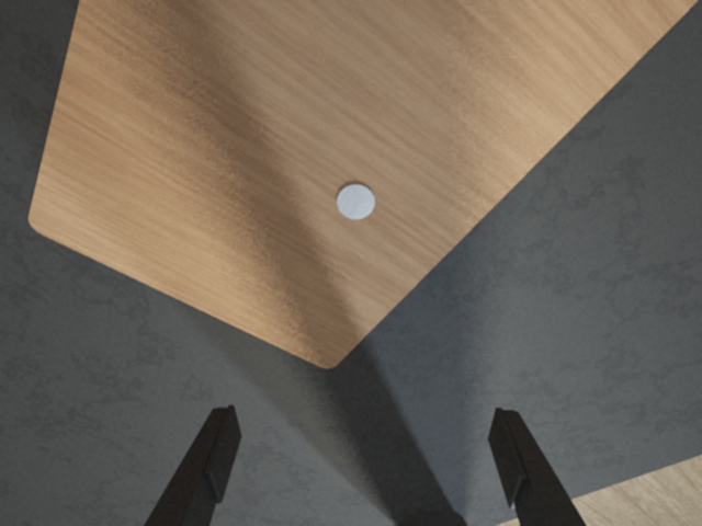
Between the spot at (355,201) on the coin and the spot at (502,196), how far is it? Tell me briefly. Roughly 0.094 m in a straight line.
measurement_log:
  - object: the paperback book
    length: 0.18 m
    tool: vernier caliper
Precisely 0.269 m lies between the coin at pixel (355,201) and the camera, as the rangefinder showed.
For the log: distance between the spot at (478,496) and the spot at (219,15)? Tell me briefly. I get 0.572 m.
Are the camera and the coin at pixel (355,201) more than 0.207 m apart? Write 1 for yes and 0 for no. 1
